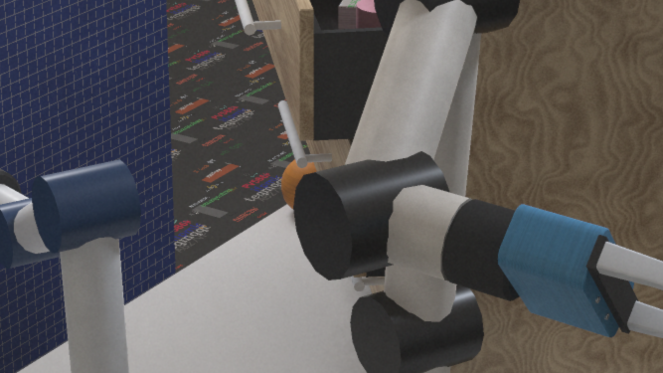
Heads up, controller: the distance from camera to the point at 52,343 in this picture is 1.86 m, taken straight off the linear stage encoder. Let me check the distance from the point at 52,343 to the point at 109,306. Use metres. 0.78 m
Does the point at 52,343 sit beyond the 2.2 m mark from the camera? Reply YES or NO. NO
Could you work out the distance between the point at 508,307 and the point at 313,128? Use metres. 0.2 m
